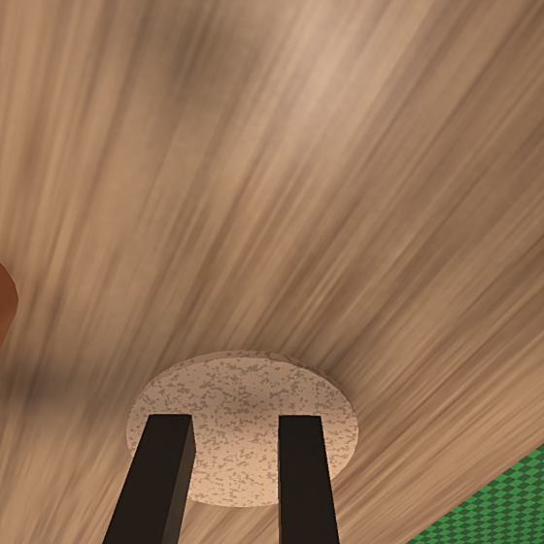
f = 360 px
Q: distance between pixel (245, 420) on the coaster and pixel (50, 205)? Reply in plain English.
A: The distance is about 10.6 centimetres.
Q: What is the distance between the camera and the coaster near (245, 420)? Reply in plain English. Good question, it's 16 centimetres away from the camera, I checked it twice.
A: That's 16 centimetres.
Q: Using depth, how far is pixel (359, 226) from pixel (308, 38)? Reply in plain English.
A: I get 5.7 centimetres.
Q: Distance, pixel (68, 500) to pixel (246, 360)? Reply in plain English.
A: It comes to 14.2 centimetres.
